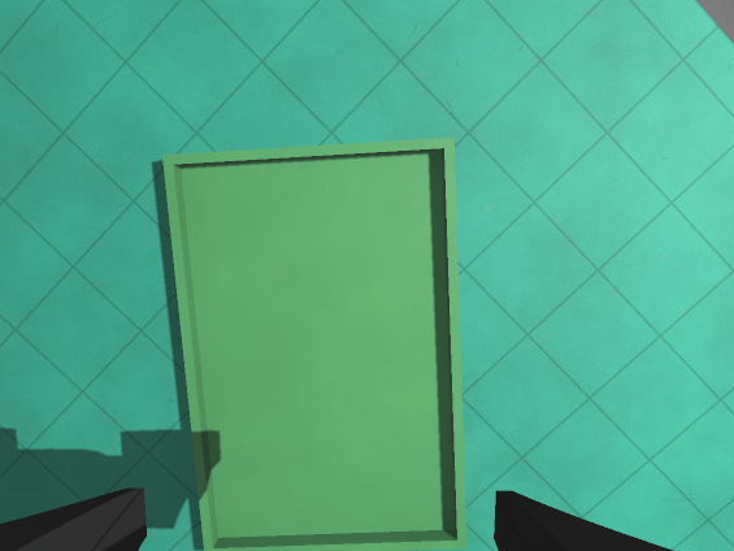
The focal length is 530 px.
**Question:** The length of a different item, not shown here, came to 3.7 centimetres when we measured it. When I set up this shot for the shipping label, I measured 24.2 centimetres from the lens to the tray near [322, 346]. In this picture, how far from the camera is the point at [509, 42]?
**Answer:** 22.8 centimetres.

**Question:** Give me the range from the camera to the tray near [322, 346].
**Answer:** 24.2 centimetres.

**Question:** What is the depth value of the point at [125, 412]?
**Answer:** 25.1 centimetres.

